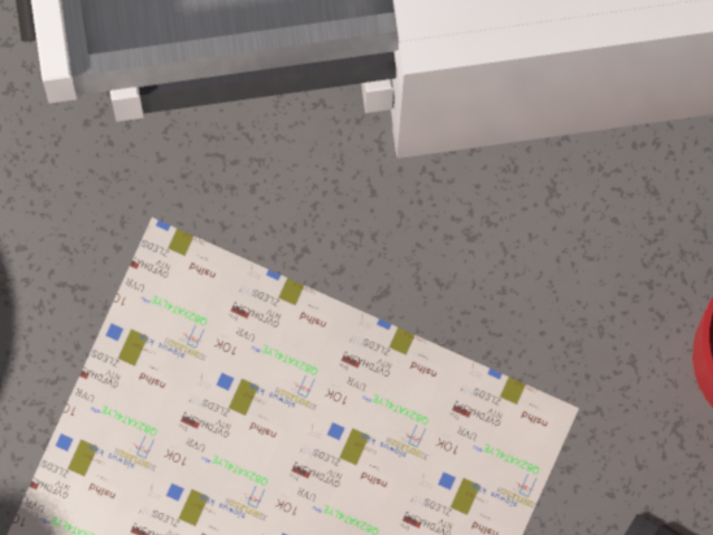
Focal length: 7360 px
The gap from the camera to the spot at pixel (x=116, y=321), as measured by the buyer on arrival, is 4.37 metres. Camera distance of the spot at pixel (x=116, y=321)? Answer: 4.37 metres
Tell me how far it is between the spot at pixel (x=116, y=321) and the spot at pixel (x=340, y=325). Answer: 0.13 metres
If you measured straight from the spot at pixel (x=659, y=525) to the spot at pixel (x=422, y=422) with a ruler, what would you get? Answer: 0.15 metres
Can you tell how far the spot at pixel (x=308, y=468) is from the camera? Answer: 4.36 metres
